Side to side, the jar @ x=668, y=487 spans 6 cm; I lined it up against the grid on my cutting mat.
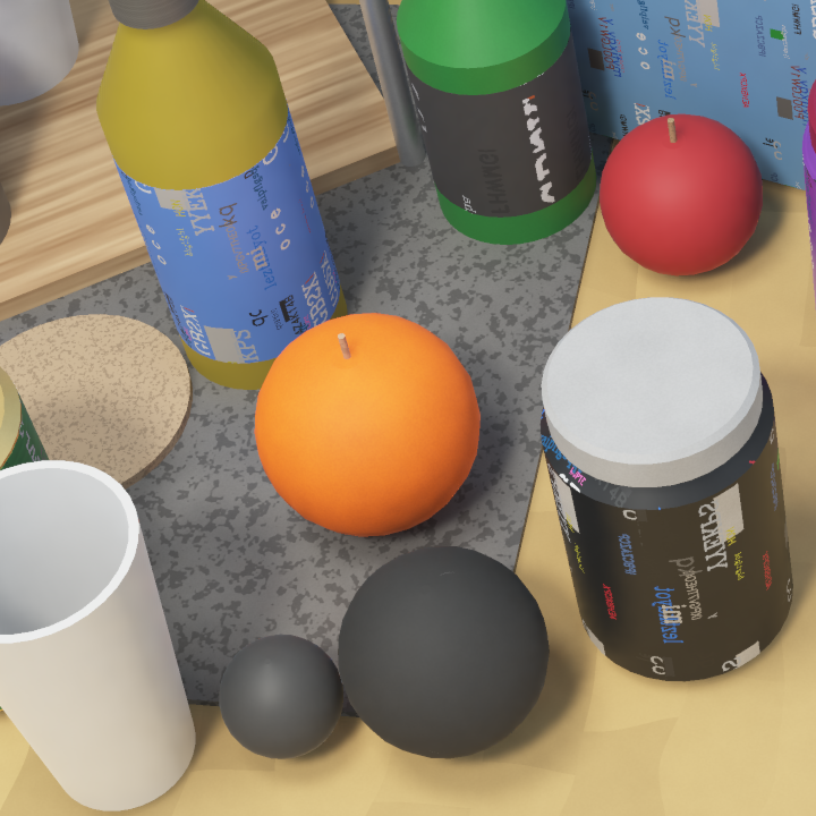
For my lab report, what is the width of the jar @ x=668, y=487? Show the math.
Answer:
Actual size = 6.0 cm (your figure)
There's nothing to calculate: the width is 6.0 cm.
